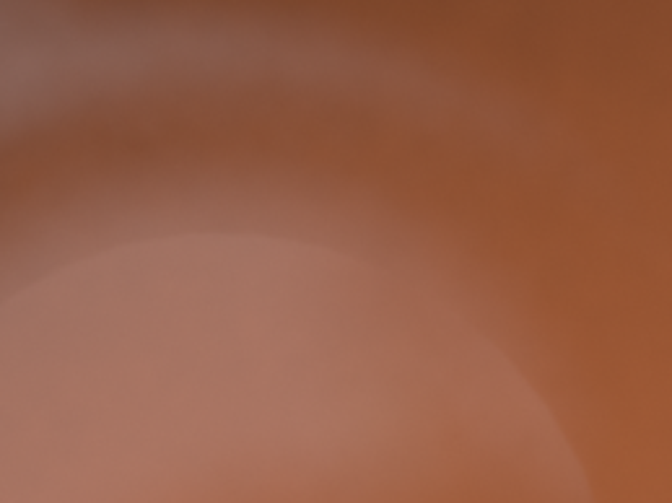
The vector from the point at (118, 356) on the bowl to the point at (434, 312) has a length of 30 millimetres.
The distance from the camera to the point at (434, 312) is 132 millimetres.
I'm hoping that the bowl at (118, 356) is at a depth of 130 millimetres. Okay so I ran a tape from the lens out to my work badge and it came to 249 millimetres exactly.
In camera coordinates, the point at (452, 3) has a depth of 124 millimetres.
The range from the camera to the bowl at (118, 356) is 134 millimetres.
